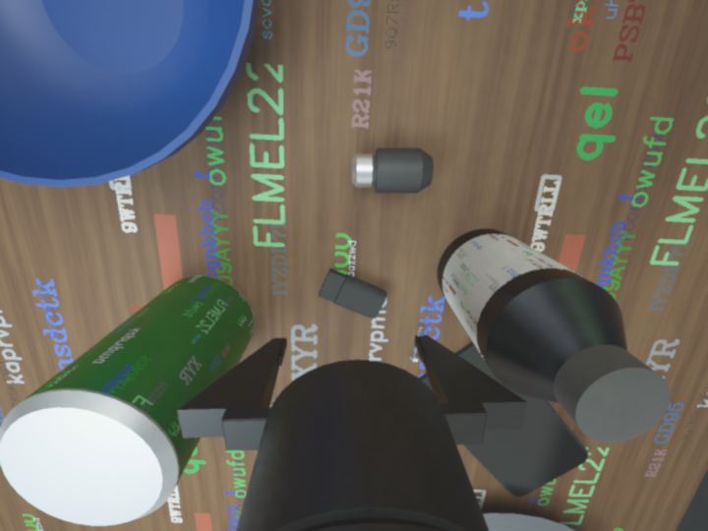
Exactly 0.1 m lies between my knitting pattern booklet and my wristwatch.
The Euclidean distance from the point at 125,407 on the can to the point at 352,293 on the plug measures 0.13 m.
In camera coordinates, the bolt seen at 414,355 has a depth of 0.25 m.
